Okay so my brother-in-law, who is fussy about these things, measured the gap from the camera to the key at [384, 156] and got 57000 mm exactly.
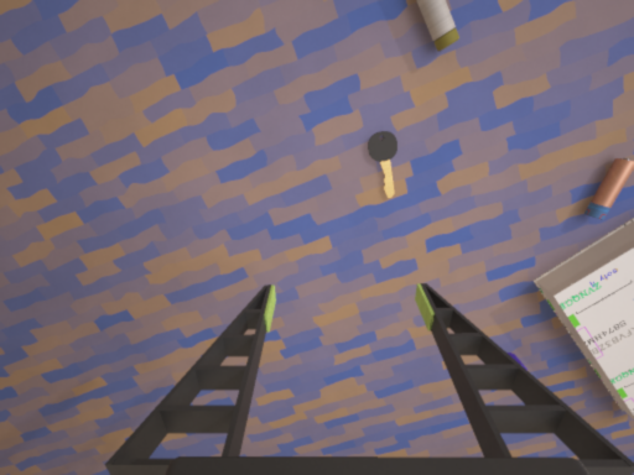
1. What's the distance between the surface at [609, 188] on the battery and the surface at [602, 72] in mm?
roughly 92 mm
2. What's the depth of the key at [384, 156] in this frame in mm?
It looks closer to 264 mm, so I'd double-check that 57000 mm.
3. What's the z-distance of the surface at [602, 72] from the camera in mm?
I'd say 245 mm.
